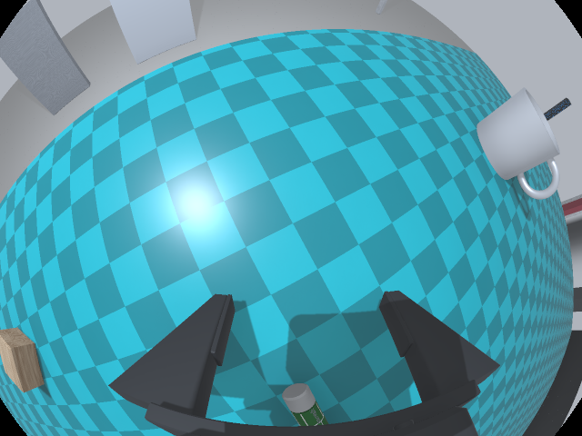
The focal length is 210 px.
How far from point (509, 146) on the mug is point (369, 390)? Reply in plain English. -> The straight-line distance between point (509, 146) on the mug and point (369, 390) is 0.245m.
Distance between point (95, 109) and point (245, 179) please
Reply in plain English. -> The distance from point (95, 109) to point (245, 179) is 0.16m.
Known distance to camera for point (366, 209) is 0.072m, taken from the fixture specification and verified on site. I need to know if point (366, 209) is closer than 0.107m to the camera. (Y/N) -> Y
